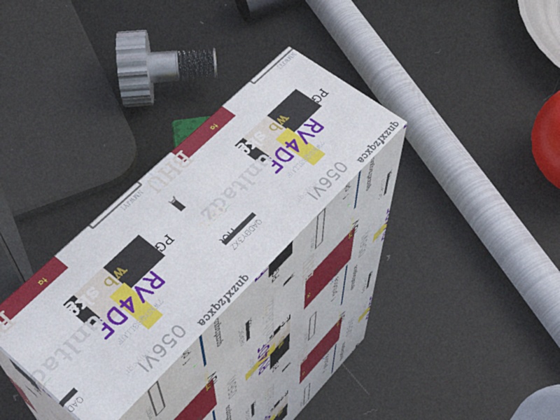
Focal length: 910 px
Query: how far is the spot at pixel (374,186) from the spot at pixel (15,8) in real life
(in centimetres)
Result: 37.7 centimetres.
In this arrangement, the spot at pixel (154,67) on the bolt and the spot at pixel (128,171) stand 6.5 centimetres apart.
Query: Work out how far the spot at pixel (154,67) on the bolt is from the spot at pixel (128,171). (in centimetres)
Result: 6.5 centimetres.
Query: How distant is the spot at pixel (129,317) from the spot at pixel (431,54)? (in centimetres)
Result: 36.5 centimetres.
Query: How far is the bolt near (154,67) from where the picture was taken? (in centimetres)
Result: 54.6 centimetres.
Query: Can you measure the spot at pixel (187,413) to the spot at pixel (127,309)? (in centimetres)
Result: 5.3 centimetres.
